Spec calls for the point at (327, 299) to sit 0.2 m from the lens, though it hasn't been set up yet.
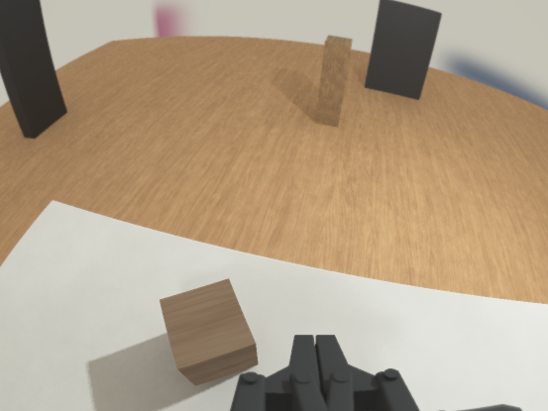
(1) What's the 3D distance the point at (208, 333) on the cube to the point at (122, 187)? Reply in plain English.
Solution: Roughly 1.71 m in a straight line.
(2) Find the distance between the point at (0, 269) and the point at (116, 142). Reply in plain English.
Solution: About 2.068 m, straight-line.
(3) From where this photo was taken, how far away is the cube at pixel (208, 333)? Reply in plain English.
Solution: I'd say 0.111 m.
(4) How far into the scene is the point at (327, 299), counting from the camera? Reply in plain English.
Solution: It's roughly 0.158 m from the lens.
